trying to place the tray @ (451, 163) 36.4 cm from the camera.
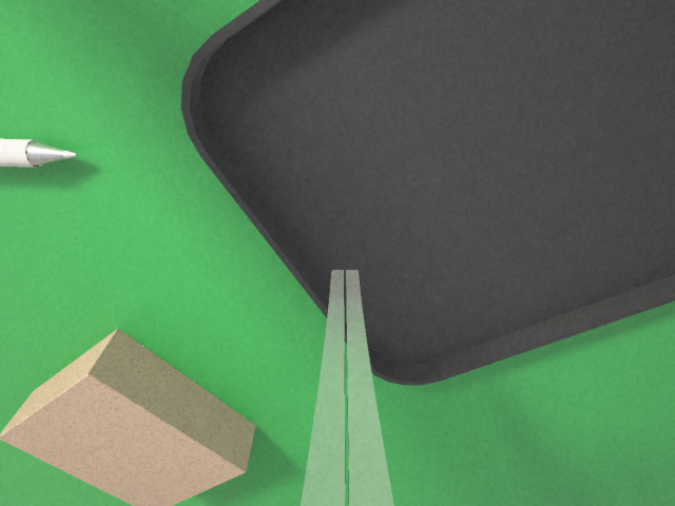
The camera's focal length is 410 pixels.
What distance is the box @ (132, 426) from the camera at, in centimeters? Around 27.9 cm.
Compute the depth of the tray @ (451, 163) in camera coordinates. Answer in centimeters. Around 21.3 cm.
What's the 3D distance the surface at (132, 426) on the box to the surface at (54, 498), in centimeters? Around 23.9 cm.
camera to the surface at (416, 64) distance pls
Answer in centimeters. Around 18.7 cm.
